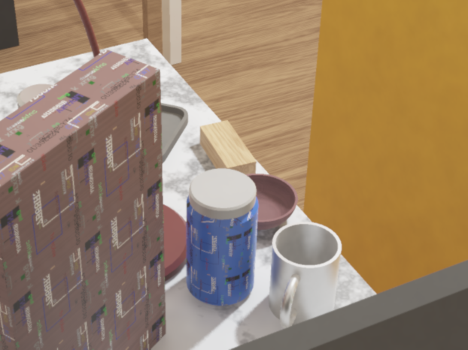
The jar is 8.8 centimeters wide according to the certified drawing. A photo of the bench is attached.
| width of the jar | 8.8 centimeters |
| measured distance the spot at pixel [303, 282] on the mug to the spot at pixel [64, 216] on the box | 38.2 centimeters |
